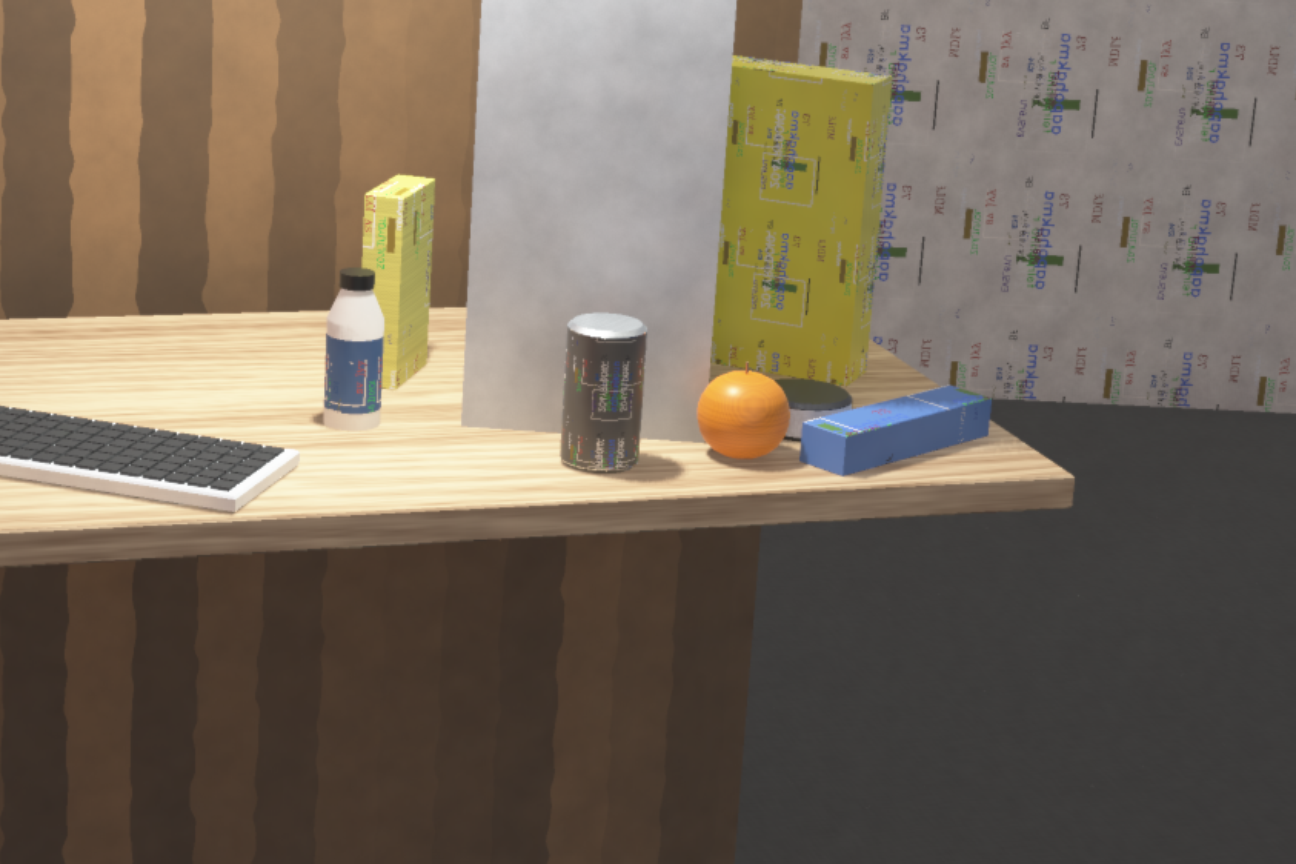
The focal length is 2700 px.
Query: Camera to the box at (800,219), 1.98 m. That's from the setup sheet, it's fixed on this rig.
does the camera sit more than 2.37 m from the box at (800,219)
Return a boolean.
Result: False
